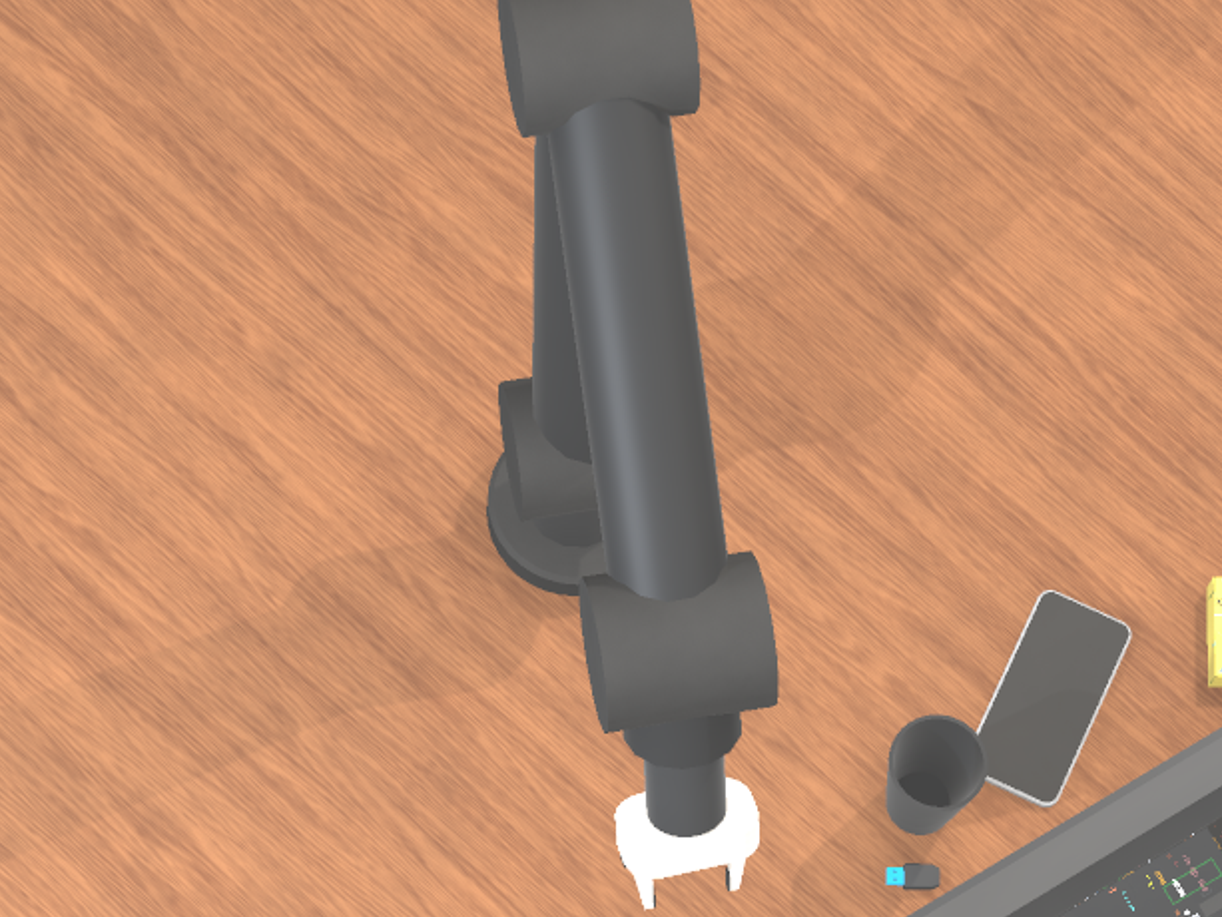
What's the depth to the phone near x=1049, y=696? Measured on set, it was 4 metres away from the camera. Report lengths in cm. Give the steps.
Distance from the camera ≈ 400.0 cm (from the question)
There's nothing to calculate: the depth is 400.0 cm.
